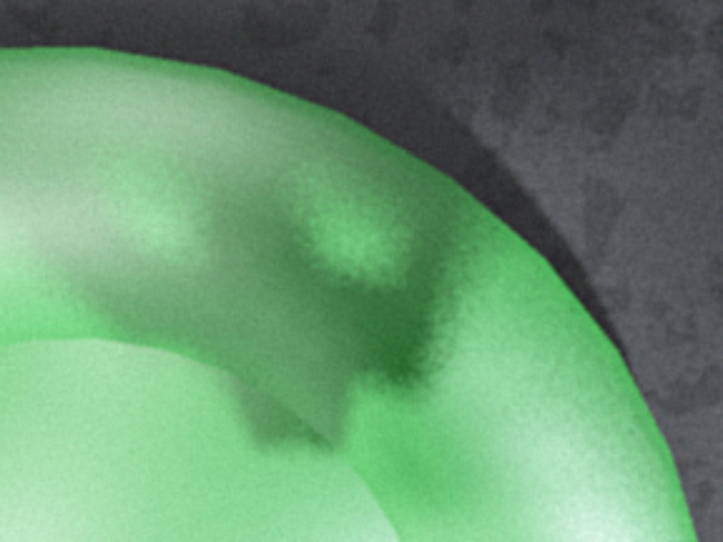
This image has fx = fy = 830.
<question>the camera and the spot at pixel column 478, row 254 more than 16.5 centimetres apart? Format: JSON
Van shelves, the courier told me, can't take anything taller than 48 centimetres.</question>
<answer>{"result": false}</answer>
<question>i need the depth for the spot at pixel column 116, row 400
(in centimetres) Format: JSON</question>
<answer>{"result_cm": 14.5}</answer>
